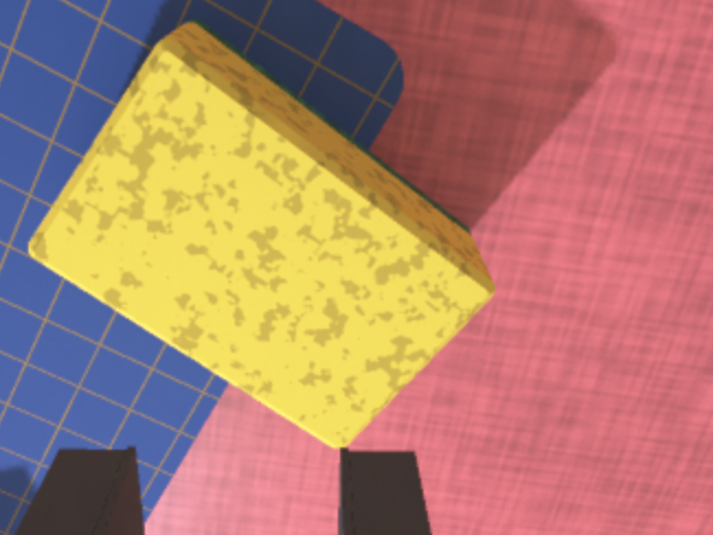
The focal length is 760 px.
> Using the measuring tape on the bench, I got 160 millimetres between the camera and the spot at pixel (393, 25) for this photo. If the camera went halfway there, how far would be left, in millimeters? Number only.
80
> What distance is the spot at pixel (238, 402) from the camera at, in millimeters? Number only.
196
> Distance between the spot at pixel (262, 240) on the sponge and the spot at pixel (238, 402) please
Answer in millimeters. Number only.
68
